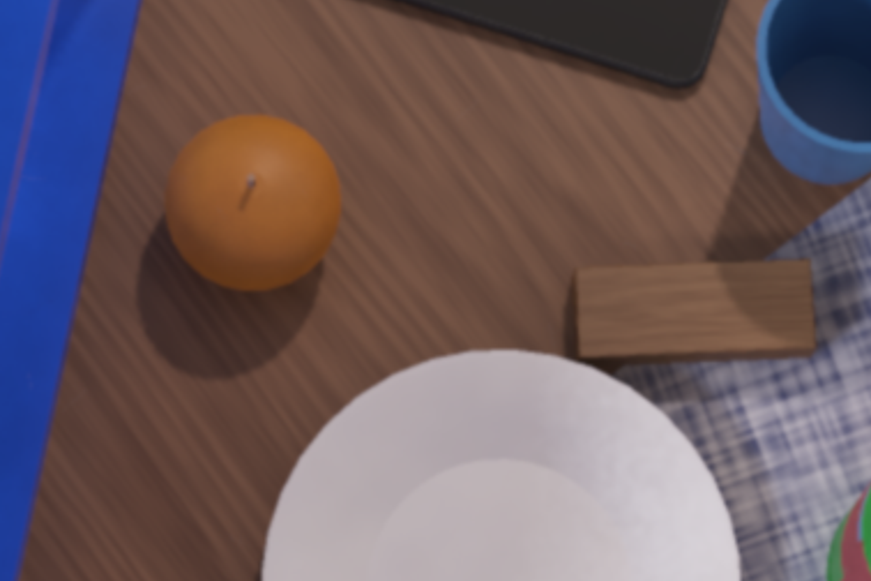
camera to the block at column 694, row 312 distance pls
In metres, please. 1.48
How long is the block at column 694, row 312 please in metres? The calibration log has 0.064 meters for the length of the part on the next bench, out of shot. 0.08
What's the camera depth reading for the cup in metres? 1.53
